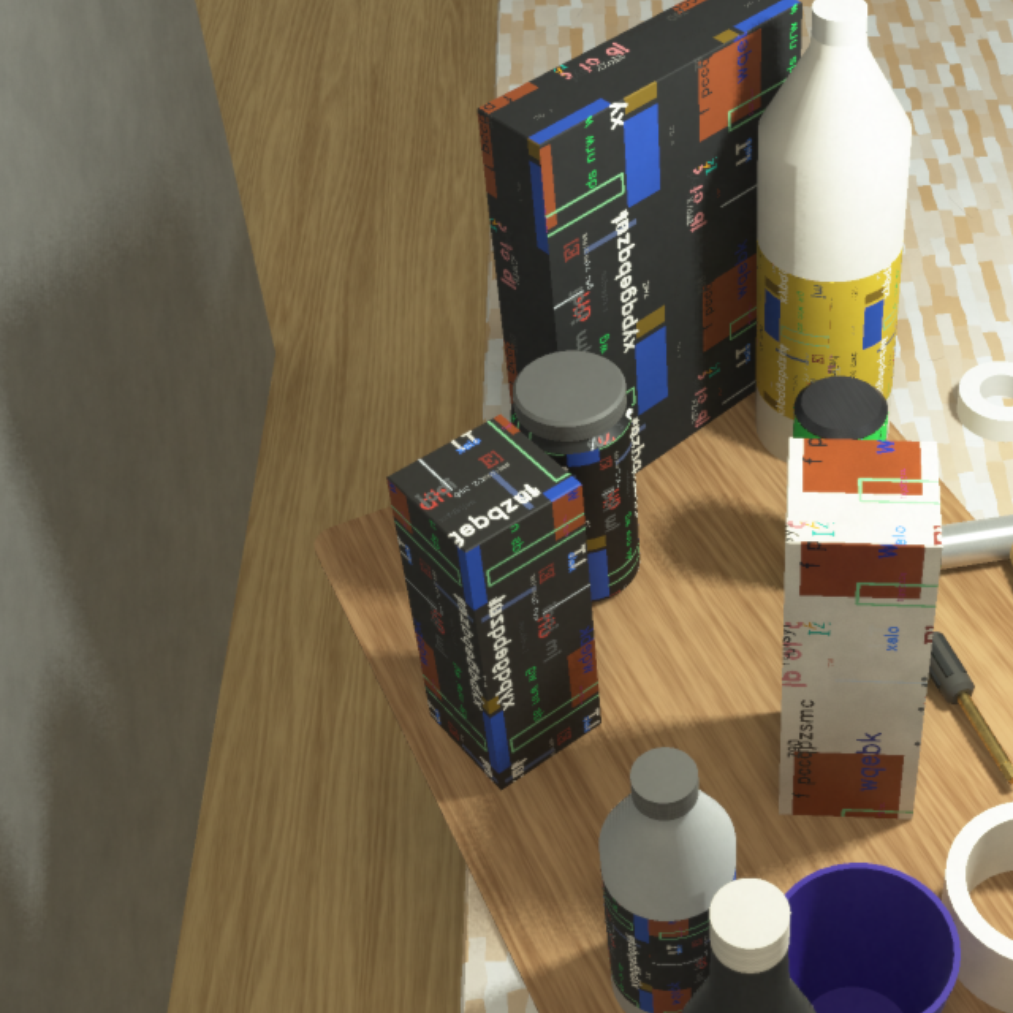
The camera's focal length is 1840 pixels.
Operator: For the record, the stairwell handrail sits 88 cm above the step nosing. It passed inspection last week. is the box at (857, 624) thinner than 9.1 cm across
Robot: Yes.
